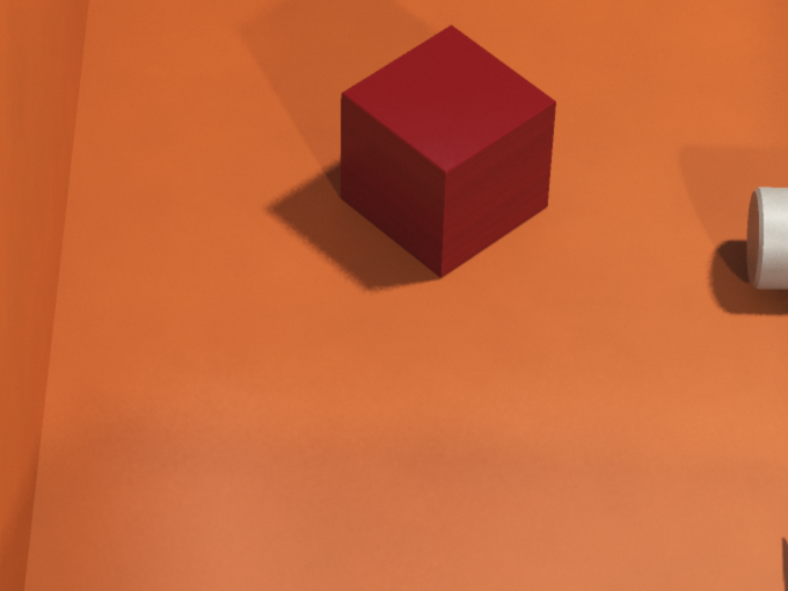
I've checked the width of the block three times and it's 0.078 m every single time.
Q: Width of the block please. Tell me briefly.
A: It's 0.078 m.
